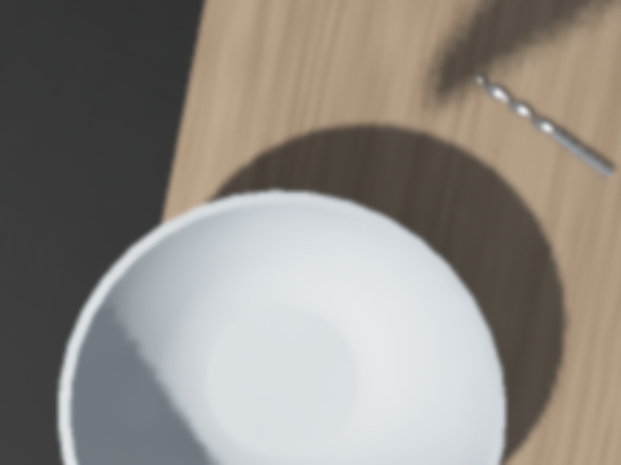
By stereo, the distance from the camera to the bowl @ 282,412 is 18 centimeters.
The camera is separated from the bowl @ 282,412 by 18 centimeters.
